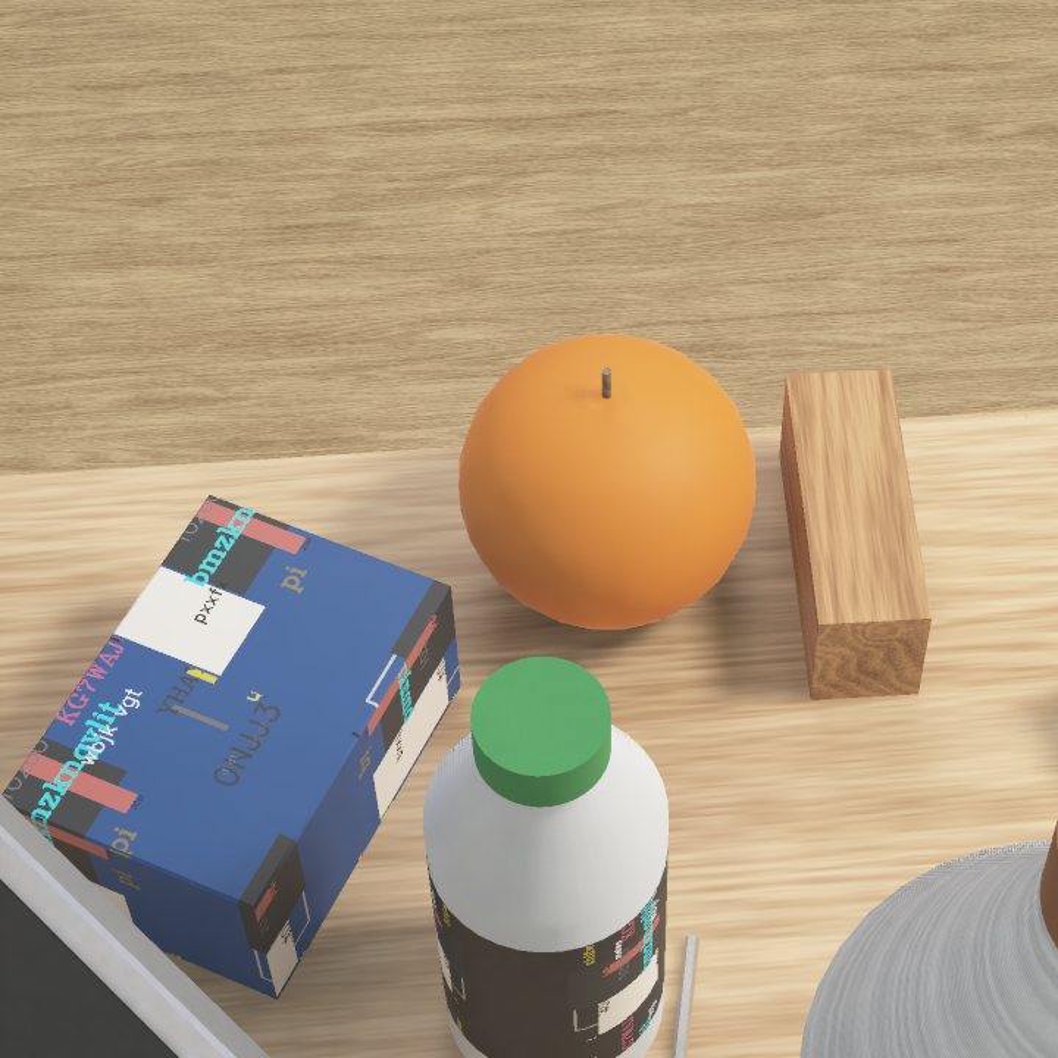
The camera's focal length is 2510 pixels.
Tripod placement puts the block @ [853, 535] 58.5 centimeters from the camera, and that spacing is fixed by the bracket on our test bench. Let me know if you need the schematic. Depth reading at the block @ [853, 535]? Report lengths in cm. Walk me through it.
Depth = 58.5 cm (your figure)
So the depth is 58.5 cm.
